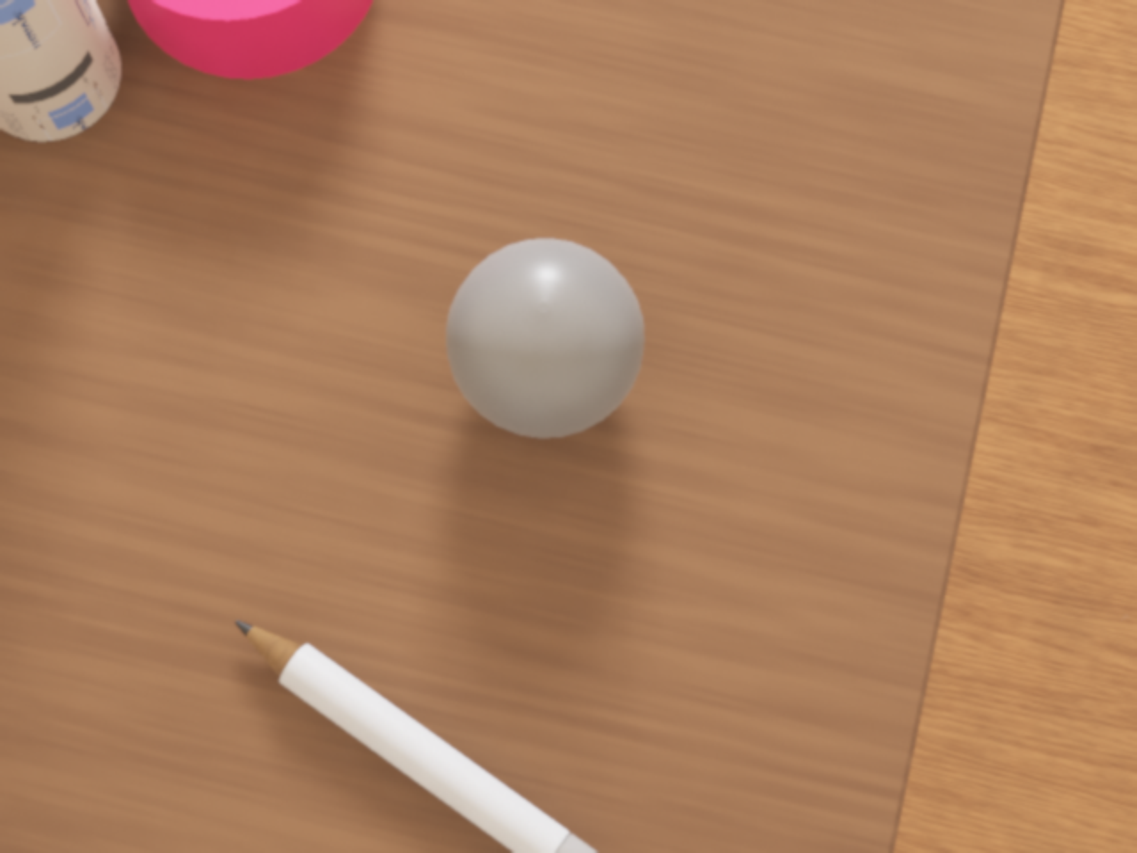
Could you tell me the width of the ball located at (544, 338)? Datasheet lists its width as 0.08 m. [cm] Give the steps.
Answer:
Physical size ≈ 8.0 cm (given)
No estimate is needed, so the answer is 8.0 cm.
